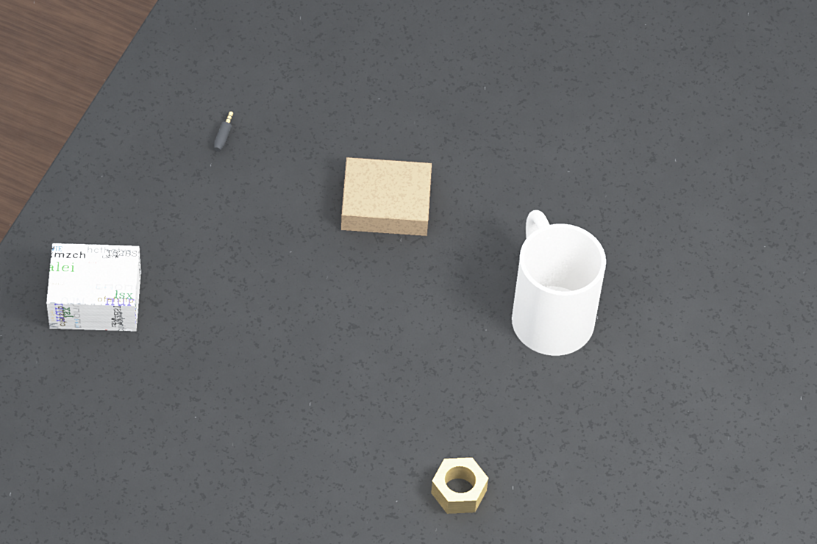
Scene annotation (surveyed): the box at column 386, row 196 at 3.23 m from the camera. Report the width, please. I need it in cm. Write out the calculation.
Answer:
Distance from the camera: about 323.0 cm (given)
Endpoints: (344, 193), (429, 199)
Size in the image = sqrt((429 - 344)^2 + (199 - 193)^2) = 85 px
Focal length: about 2790 px
True size = distance from the camera * size in the image / focal length = 323.0 * 85 / 2790 = 9.8 cm
